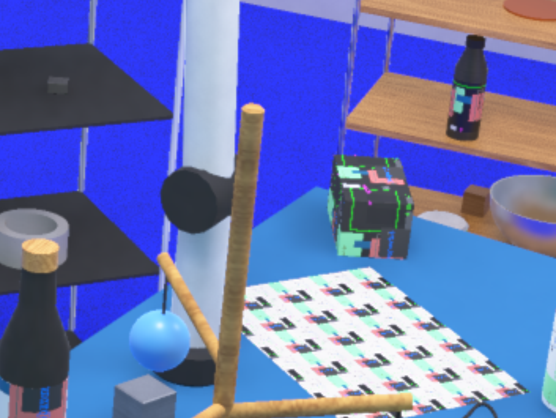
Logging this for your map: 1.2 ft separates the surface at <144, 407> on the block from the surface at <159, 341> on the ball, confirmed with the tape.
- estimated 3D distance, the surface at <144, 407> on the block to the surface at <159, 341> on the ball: 1.2 ft
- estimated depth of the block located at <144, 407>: 5.2 ft
